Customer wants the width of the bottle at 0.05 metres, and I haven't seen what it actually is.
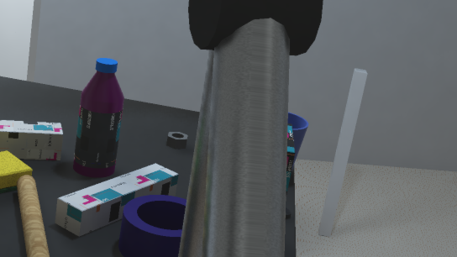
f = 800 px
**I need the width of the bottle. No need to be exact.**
0.06 metres.

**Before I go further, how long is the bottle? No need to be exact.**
0.17 metres.

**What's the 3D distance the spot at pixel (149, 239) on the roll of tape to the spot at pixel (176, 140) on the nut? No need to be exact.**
0.38 metres.

